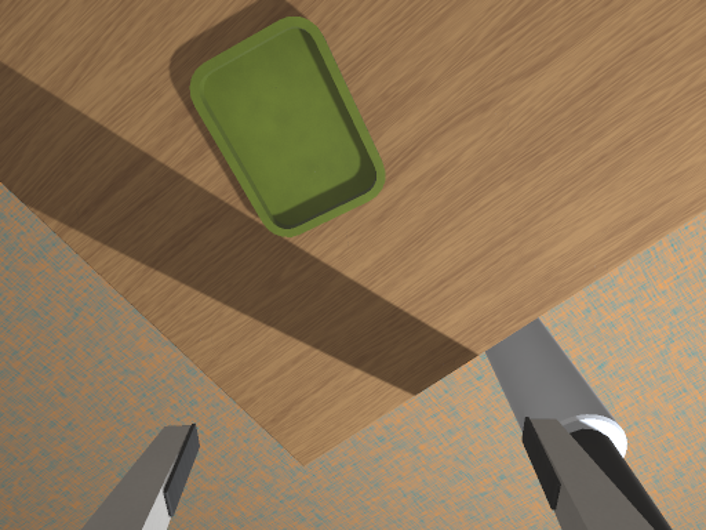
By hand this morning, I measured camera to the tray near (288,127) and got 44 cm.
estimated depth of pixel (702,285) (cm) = 141
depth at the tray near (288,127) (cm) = 44
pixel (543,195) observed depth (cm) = 47
